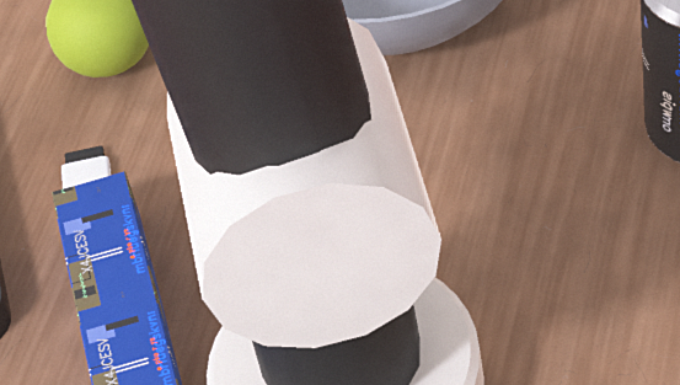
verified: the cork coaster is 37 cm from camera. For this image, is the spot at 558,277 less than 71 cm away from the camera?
No.

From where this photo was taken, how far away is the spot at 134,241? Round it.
The camera is 102 cm from the spot at 134,241.

